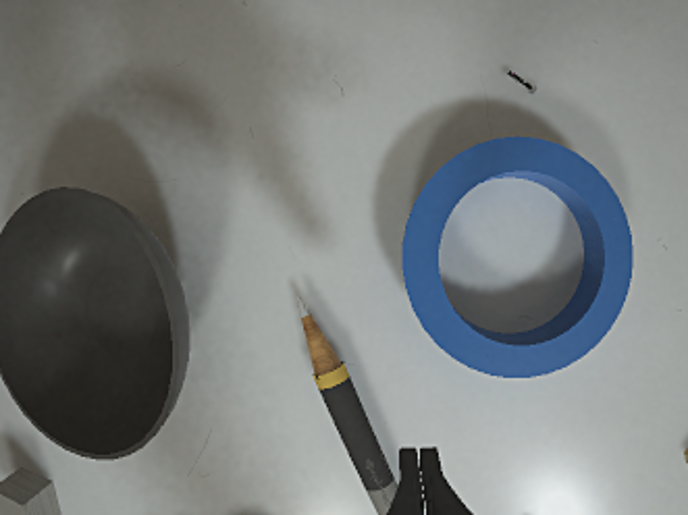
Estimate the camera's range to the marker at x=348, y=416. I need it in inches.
Maybe 7.7 inches.
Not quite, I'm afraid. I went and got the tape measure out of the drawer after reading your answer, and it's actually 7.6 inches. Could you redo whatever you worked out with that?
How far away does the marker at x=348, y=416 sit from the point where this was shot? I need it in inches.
From what you told me, 7.6 inches.
